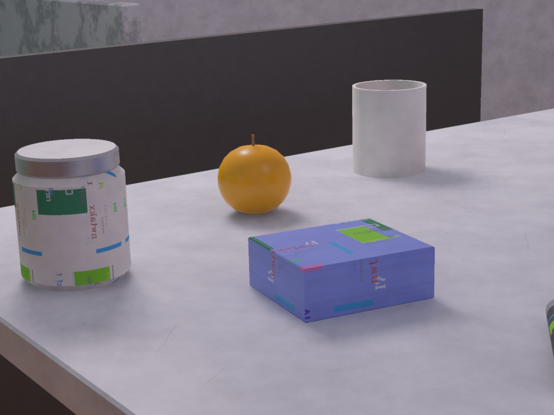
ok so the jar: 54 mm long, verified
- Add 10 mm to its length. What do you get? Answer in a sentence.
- Going by the figure you gave, it's 64 mm.
